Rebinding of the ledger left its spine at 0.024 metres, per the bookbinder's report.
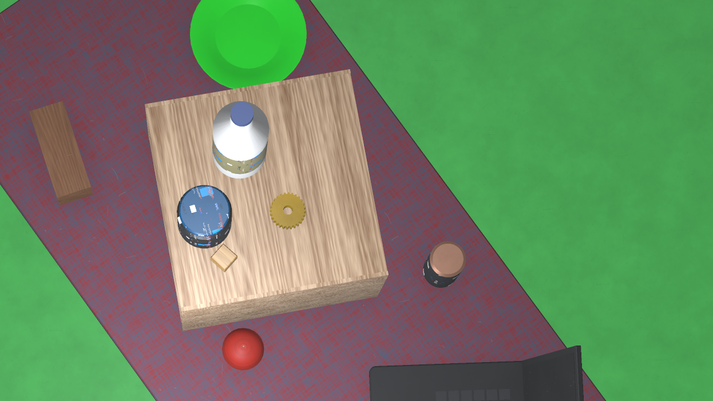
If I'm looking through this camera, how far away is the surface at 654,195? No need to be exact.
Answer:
~5 metres
